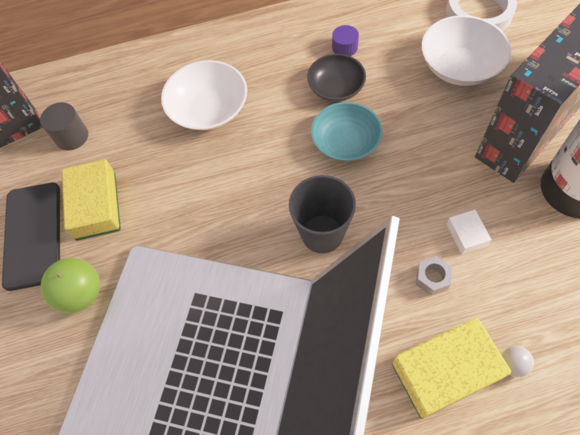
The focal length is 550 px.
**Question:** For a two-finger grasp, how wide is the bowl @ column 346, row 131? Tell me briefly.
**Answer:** Measured across, the bowl @ column 346, row 131 comes to 9.7 centimetres.

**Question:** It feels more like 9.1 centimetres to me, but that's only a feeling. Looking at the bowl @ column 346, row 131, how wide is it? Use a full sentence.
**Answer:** The span of the bowl @ column 346, row 131 from edge to edge is 9.7 centimetres.

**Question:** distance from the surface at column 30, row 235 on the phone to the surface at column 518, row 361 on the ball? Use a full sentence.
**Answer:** As the crow flies, the surface at column 30, row 235 on the phone to the surface at column 518, row 361 on the ball is 61.6 centimetres.

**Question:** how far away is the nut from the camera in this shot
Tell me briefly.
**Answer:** The depth of the nut is 67 centimetres.

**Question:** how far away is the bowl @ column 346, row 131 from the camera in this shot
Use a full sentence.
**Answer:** Measured from the camera, the bowl @ column 346, row 131 is 77.7 centimetres away.

